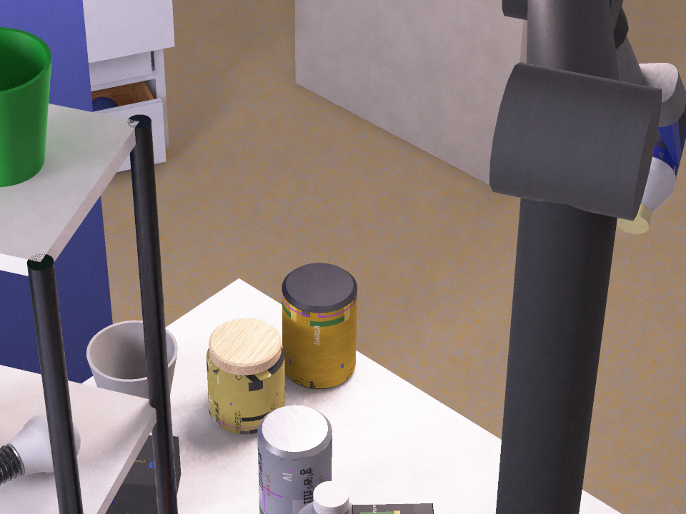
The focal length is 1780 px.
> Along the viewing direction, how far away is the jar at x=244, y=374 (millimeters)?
1684
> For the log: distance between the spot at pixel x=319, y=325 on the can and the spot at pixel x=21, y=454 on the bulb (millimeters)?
495
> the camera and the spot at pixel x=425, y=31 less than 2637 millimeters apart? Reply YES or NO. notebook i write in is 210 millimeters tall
NO.
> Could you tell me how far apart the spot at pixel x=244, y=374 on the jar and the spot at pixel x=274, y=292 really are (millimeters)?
1330
